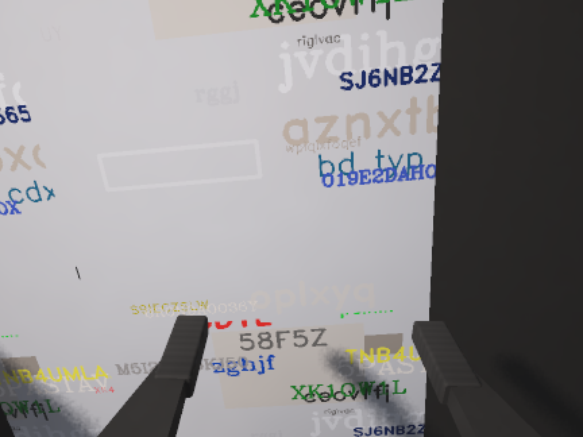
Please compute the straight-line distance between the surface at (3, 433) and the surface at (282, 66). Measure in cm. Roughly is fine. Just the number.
23
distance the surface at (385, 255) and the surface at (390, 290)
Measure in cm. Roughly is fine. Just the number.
2
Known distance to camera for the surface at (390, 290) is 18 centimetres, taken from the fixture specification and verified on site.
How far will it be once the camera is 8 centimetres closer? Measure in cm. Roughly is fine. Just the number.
10
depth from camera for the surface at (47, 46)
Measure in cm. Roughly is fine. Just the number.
13
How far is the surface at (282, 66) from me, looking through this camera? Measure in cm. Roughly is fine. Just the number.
14
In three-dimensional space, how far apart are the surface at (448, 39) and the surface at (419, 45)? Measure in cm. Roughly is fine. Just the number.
1
